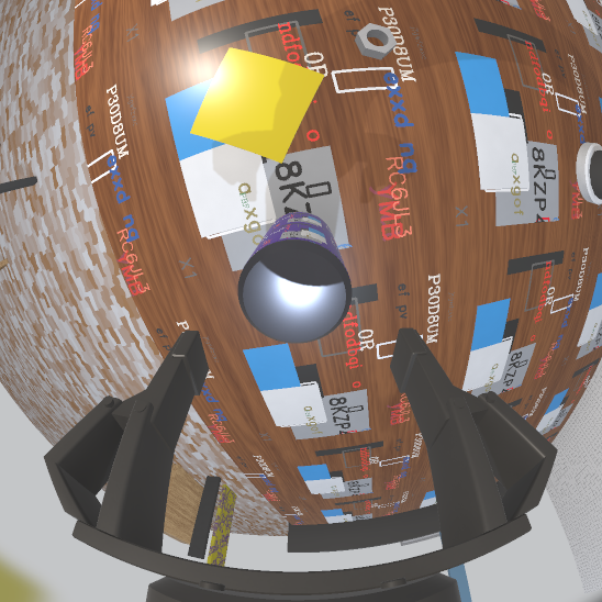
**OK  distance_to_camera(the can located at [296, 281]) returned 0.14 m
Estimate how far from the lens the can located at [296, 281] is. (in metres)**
0.14 m

